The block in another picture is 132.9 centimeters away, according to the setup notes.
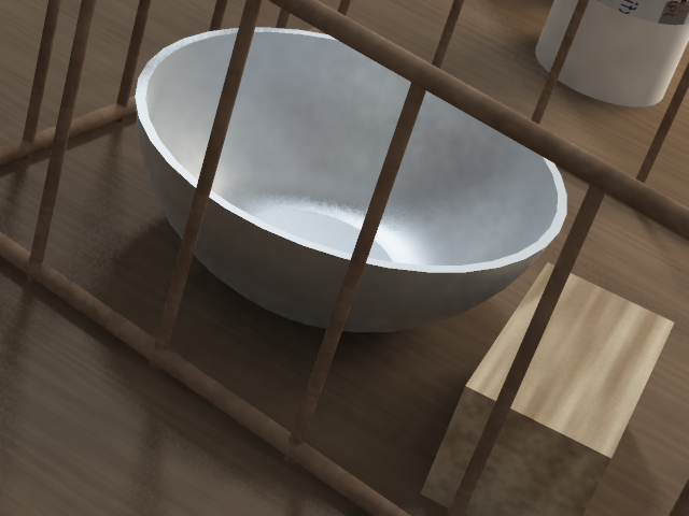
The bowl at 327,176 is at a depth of 50.8 centimeters.
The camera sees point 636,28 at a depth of 62.5 centimeters.
